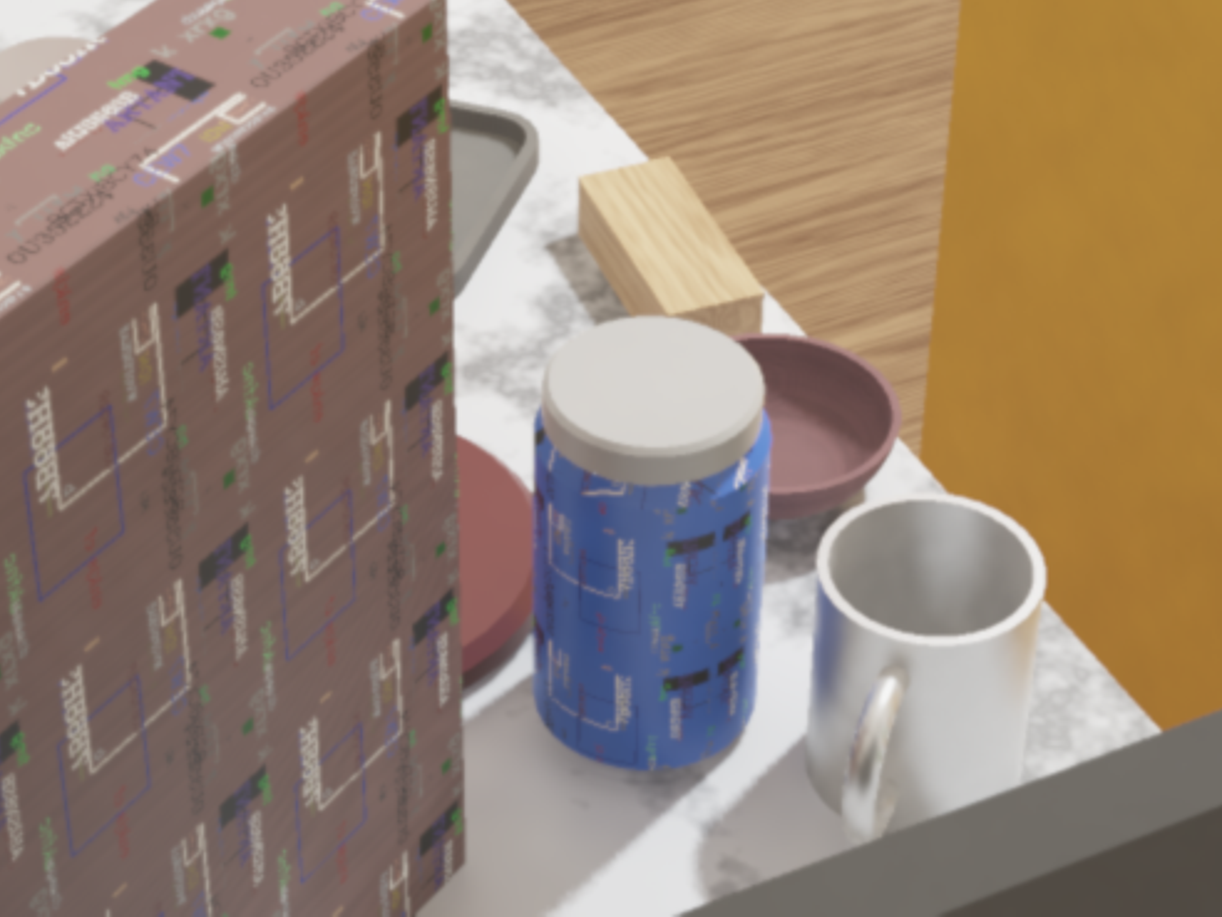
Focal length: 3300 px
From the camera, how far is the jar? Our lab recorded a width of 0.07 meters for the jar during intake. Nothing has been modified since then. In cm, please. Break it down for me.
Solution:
Real span = 7.0 cm, as given
Opposite edges: (535, 542), (763, 542)
Span in the image = 763 − 535 = 228 px
Depth = focal length × real span / span in the image = 3300 × 7.0 / 228 = 101.3 cm
